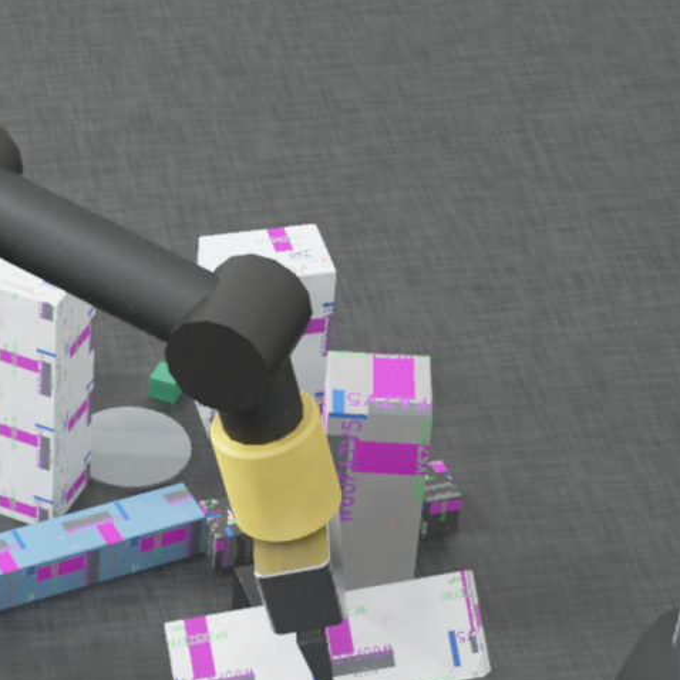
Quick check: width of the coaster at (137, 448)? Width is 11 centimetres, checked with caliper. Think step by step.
Physical size ≈ 11.0 cm (from the question)
So the width is 11.0 cm.
